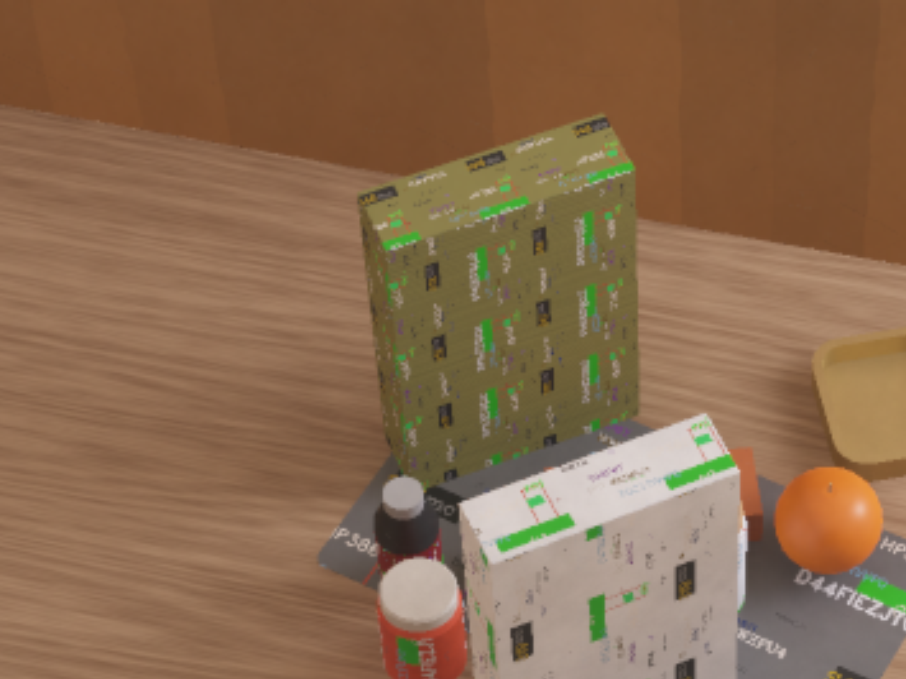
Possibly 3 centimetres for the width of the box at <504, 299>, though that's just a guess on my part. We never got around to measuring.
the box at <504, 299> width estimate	21 centimetres
